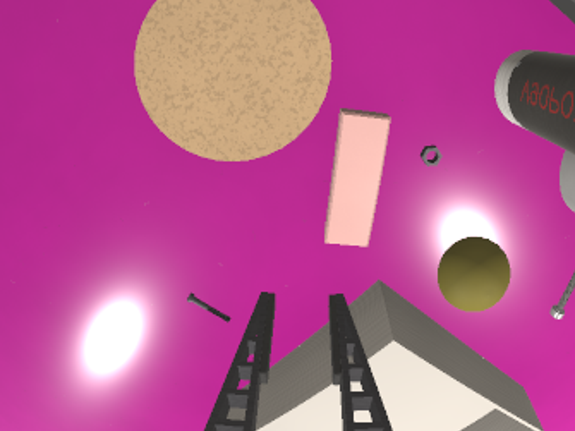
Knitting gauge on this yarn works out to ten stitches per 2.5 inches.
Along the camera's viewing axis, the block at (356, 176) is 7 inches out.
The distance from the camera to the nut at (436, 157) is 7 inches.
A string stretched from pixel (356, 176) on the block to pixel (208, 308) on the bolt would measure 5 inches.
